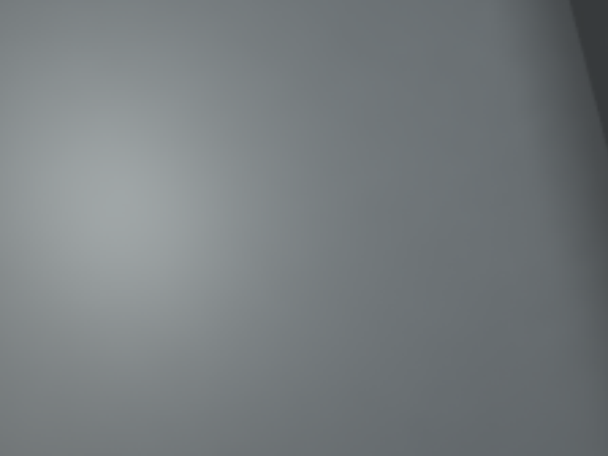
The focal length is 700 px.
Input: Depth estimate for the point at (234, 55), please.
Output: I'd estimate 23 cm.
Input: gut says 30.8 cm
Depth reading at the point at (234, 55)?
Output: The depth is 23 cm.
